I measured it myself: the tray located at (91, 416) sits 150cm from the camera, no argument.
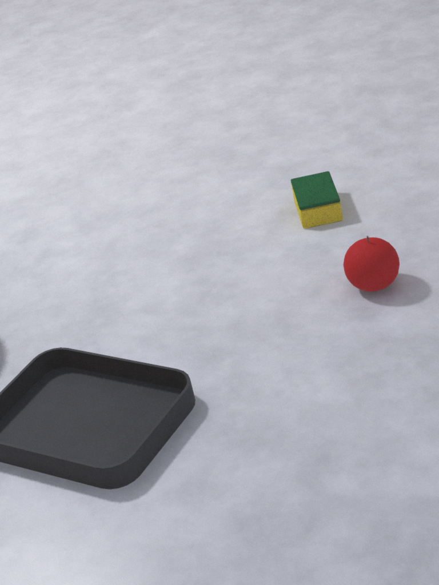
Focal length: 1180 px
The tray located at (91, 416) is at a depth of 150cm.
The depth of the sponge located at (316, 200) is 178cm.
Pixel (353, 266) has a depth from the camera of 159cm.
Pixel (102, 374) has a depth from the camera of 157cm.
